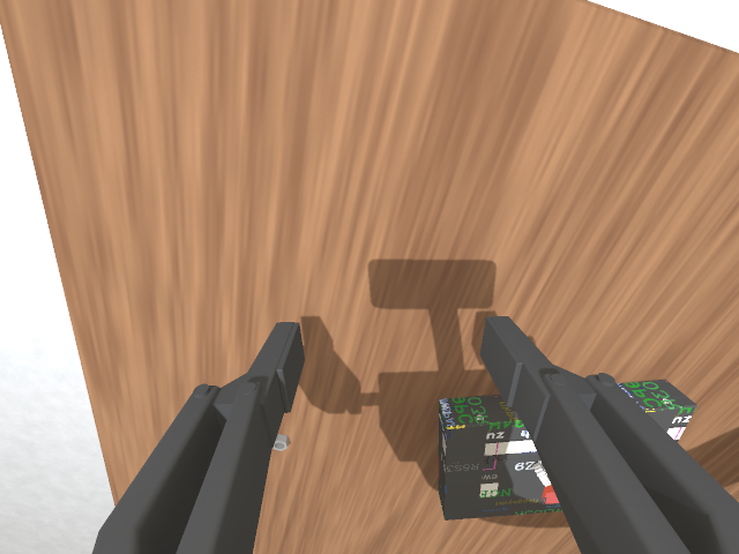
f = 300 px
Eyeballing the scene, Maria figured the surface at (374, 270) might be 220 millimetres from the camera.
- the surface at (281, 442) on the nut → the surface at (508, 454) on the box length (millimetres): 146
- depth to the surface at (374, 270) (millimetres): 150
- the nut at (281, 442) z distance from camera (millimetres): 198
